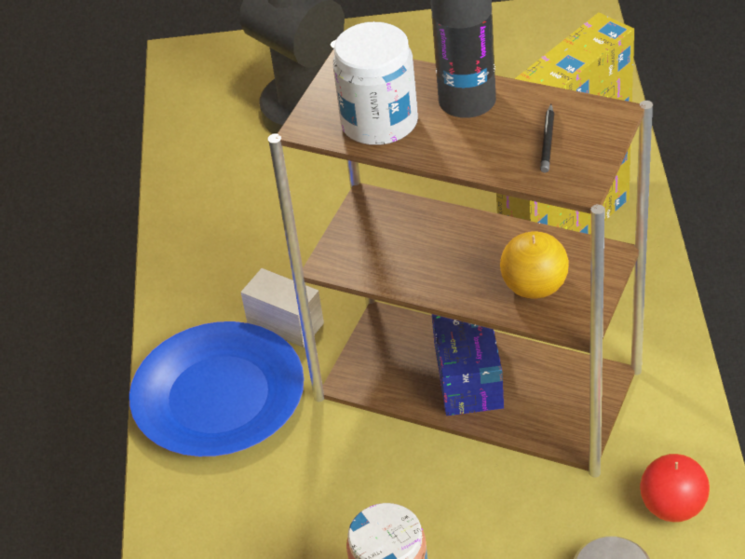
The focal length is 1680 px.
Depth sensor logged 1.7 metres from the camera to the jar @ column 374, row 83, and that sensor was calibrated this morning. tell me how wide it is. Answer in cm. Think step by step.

Depth = 170.0 cm, as given
Opposite edges: (336, 87), (413, 79)
Span in pixels = √((413 - 336)² + (87 - 79)²) = 77 px
Actual span = depth · span in pixels / focal length = 170.0 · 77 / 1680 = 7.8 cm
